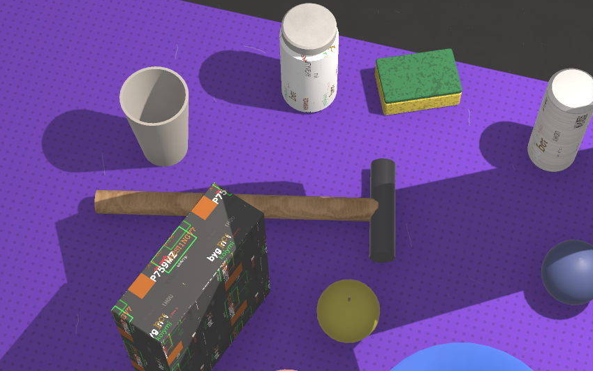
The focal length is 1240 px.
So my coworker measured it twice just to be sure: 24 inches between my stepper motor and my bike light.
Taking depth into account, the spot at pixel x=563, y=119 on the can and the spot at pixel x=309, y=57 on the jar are 10.5 inches apart.
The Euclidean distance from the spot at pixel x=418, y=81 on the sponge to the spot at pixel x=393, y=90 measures 1.2 inches.
